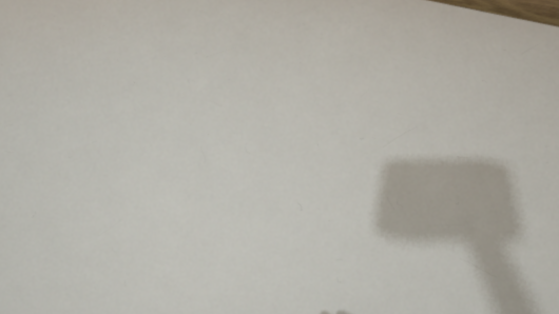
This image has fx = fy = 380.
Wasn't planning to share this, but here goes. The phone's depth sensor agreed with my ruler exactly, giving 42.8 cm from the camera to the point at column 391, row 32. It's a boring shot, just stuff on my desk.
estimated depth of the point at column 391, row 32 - 42.8 cm
